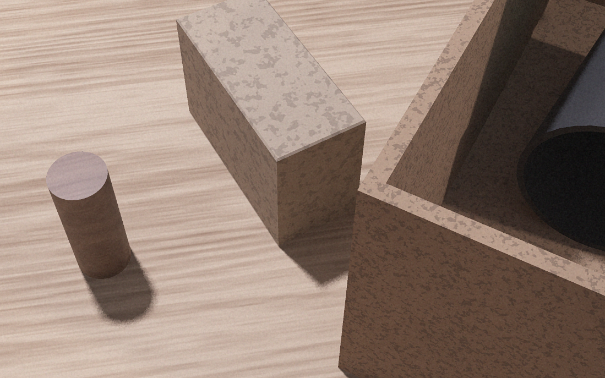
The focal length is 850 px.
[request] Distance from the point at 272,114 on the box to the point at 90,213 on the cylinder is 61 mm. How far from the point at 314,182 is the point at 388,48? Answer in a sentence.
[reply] From the point at 388,48 to the point at 314,182 it is 96 mm.
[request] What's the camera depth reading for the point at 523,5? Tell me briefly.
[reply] The camera depth at the point at 523,5 is 278 mm.
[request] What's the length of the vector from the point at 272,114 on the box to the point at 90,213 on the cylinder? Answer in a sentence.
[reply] The distance from the point at 272,114 on the box to the point at 90,213 on the cylinder is 61 mm.
